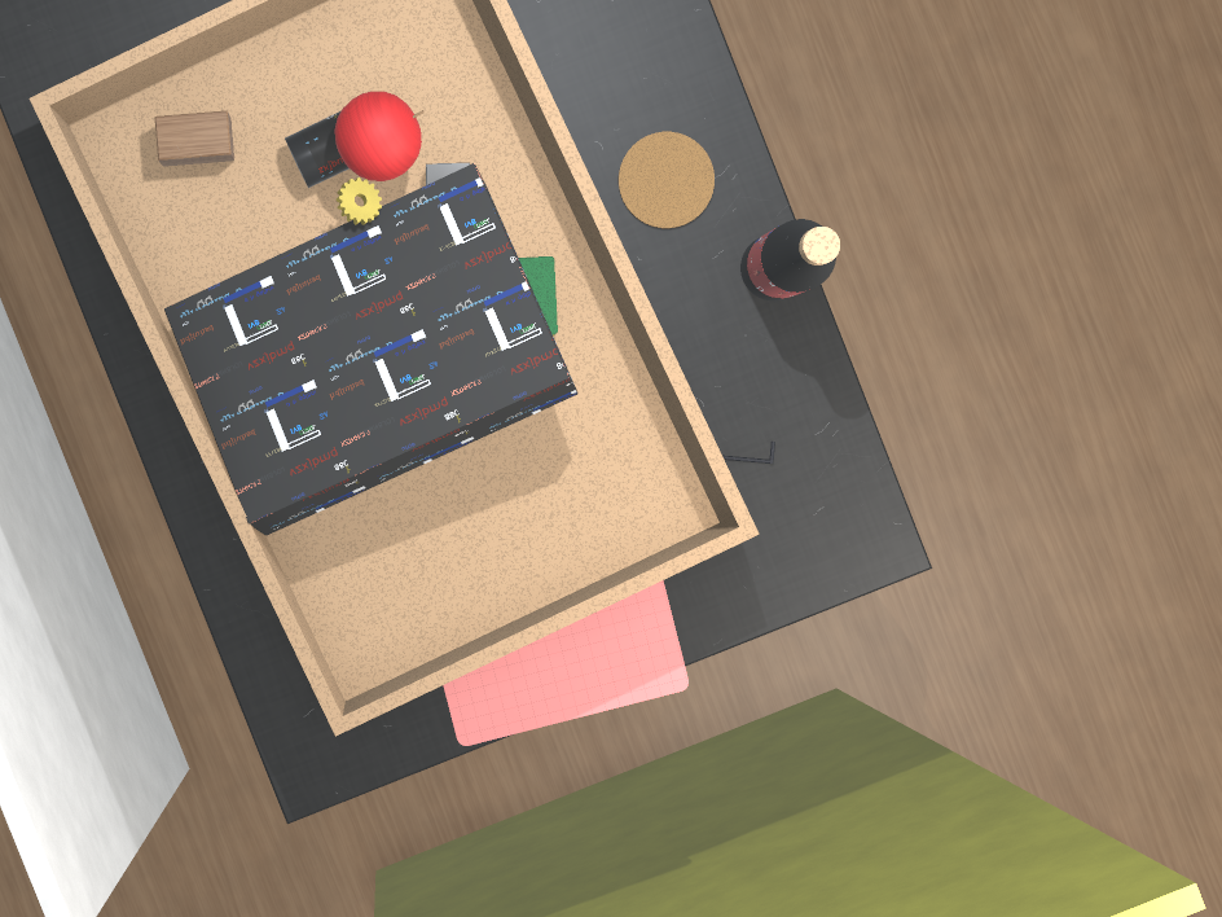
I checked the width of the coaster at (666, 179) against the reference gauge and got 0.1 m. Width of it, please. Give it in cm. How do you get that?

Real span ≈ 10.0 cm (your figure)
No estimate is needed, so the answer is 10.0 cm.
